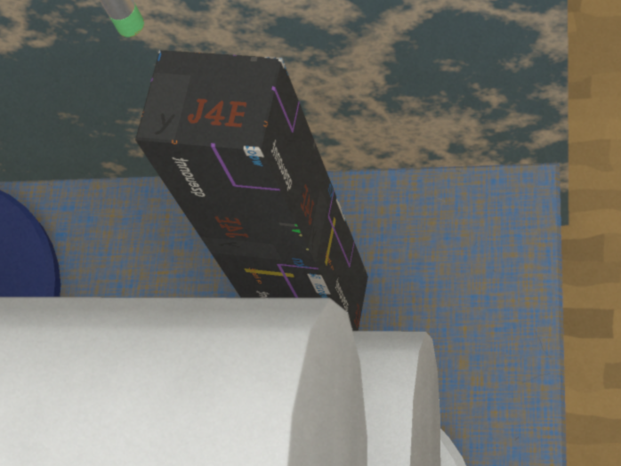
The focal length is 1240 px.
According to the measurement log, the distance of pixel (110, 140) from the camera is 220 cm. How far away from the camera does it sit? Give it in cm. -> It's 220 cm.
